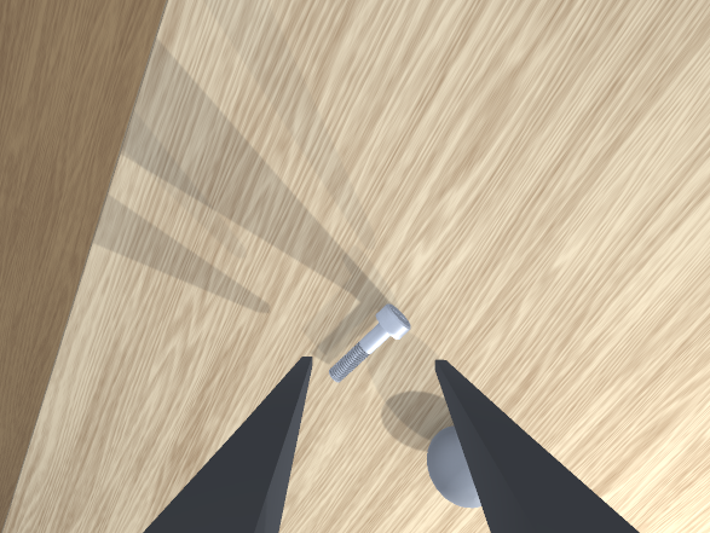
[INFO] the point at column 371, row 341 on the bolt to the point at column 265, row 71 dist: 14.7 cm
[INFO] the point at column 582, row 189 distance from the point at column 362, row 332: 14.2 cm
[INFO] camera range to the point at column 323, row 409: 21.3 cm
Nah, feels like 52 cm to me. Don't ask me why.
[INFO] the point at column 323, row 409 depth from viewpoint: 21.3 cm
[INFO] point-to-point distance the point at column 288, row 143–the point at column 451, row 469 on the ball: 19.9 cm
